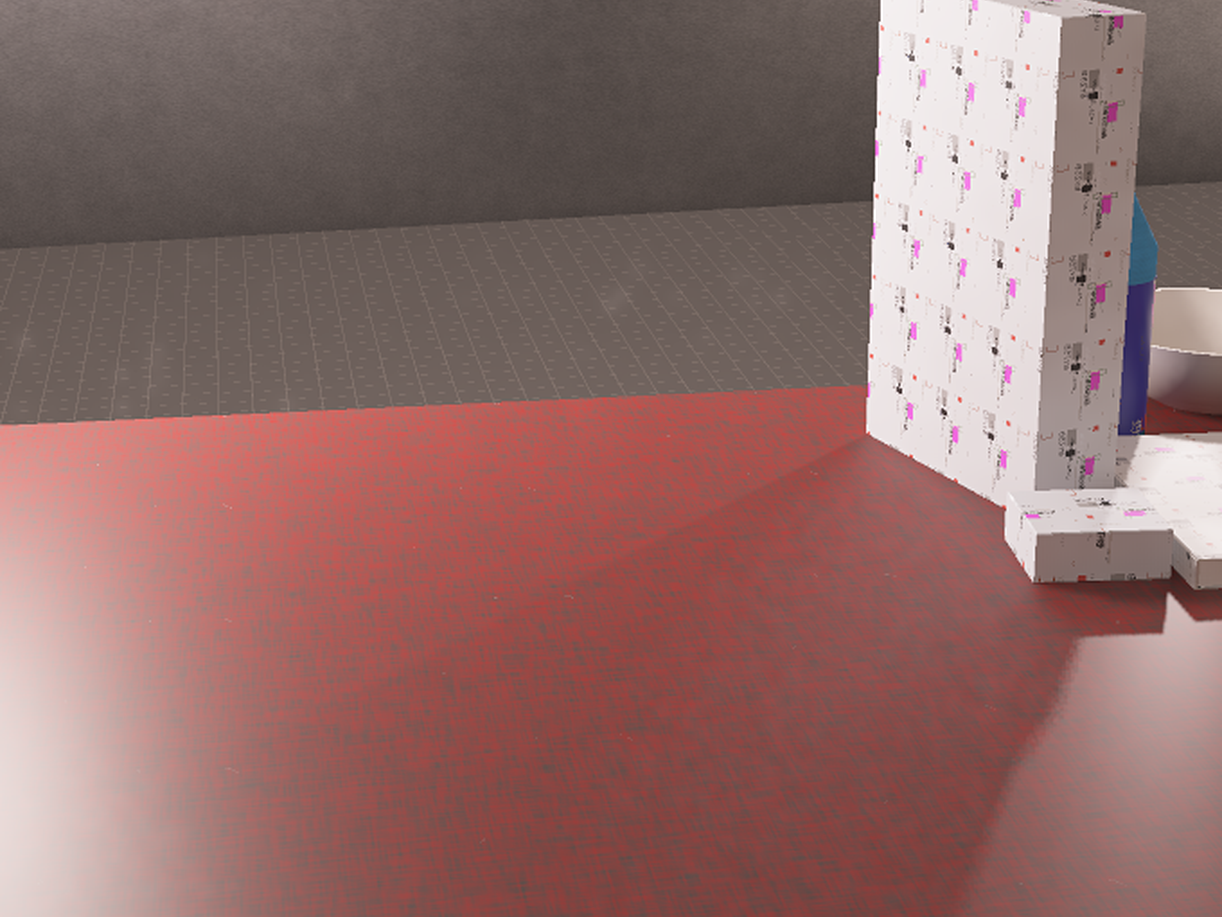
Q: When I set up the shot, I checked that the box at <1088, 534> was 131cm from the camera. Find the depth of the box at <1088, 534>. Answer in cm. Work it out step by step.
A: Depth ≈ 131.0 cm, as given
Answer: 131.0 cm
